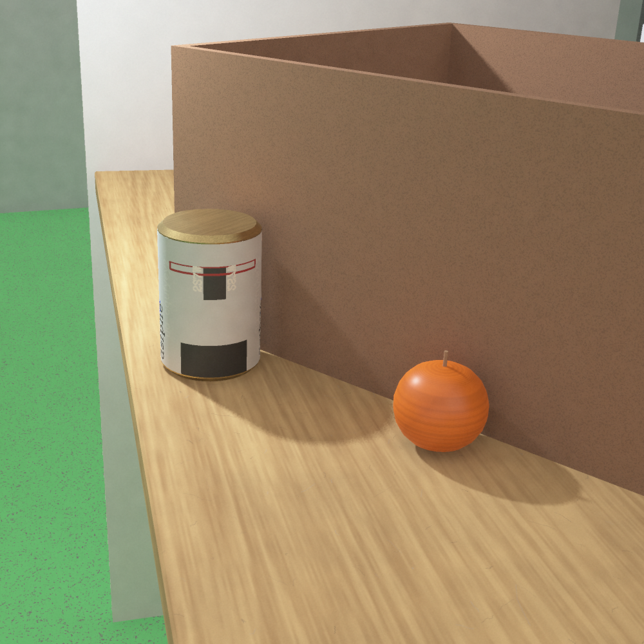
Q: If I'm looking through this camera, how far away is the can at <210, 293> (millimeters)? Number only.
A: 641
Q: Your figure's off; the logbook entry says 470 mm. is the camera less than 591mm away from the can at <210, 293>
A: Yes.
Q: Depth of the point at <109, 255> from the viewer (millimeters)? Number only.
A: 675
